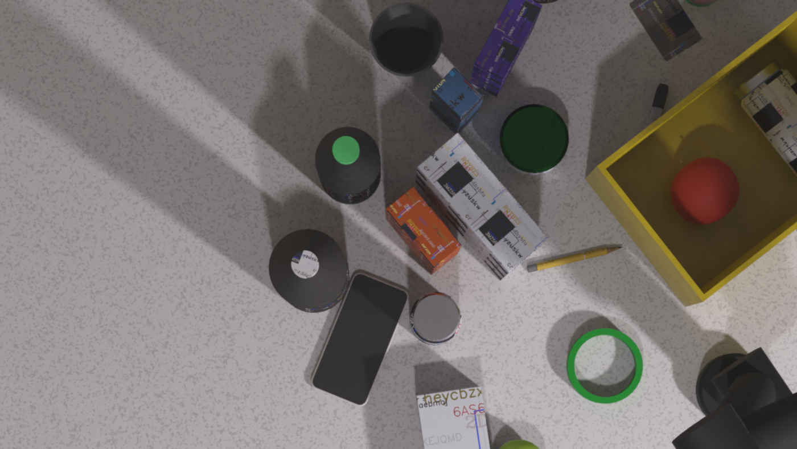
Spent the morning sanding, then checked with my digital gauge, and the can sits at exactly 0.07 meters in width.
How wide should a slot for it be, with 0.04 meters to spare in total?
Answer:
0.11 meters
